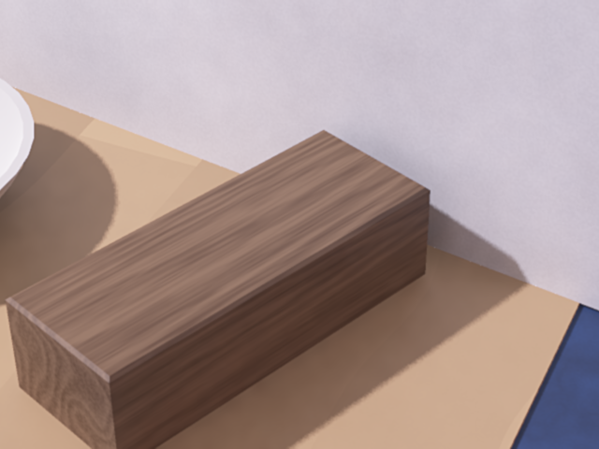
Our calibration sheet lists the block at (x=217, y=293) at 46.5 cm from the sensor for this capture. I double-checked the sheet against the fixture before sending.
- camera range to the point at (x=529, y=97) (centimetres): 48.9
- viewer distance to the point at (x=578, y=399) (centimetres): 48.6
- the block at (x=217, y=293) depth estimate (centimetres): 46.5
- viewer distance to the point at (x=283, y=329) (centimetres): 48.5
